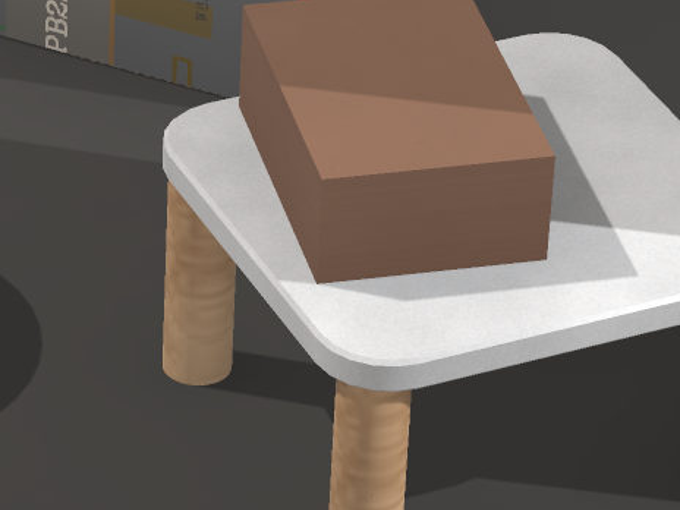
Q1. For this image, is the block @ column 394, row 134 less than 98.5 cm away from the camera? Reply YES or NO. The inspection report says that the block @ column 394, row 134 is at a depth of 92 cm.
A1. YES

